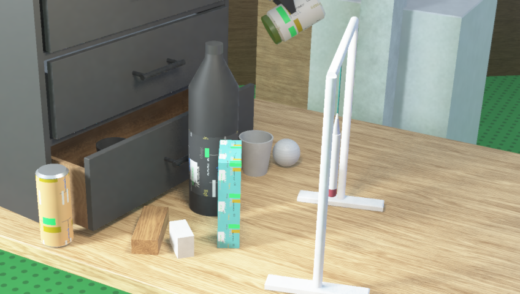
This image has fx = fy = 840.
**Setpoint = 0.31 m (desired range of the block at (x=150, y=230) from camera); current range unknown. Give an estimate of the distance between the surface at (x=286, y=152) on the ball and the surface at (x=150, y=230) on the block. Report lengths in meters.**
Close to 0.39 m.

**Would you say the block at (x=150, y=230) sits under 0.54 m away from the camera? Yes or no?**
No.

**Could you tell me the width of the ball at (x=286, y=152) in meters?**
roughly 0.05 m

